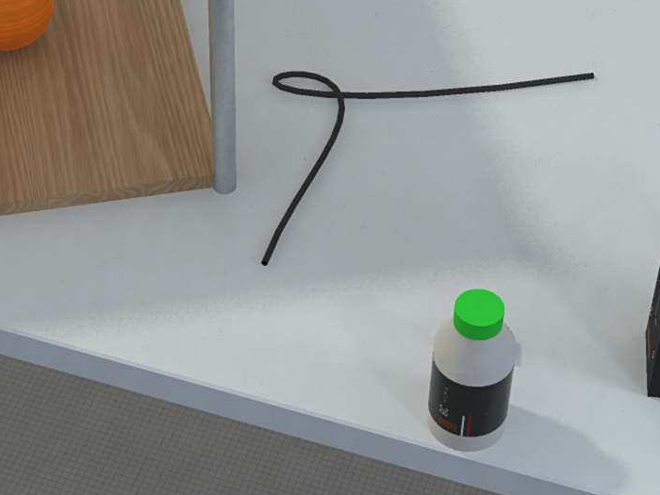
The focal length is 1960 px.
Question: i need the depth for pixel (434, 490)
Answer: 219 centimetres

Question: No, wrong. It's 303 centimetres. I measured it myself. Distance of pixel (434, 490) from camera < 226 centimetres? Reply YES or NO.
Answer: NO

